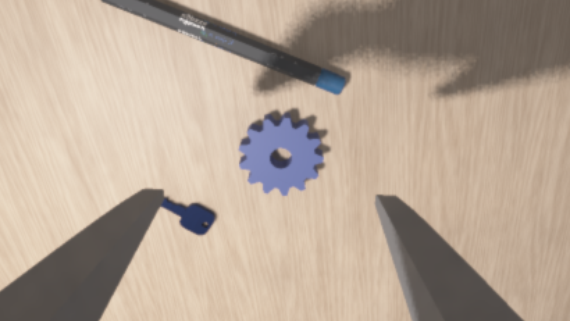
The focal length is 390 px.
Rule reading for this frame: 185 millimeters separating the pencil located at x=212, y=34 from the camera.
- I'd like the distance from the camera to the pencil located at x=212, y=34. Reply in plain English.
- 185 millimeters from the camera.
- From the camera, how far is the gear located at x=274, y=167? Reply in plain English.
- The depth is 212 millimeters.
